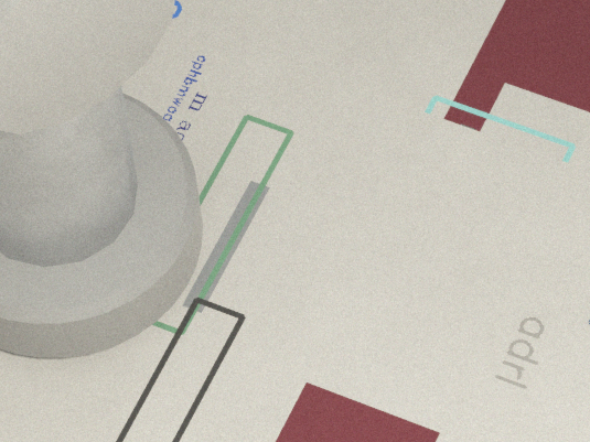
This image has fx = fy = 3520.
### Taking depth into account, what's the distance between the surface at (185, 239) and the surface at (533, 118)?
Straight line: 0.5ft.

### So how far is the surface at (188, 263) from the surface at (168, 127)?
About 0.2ft.

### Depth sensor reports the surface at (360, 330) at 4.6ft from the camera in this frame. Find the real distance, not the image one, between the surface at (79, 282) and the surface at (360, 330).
I get 0.4ft.

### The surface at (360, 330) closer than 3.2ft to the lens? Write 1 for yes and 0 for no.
0

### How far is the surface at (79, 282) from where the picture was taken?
The camera is 4.5ft from the surface at (79, 282).

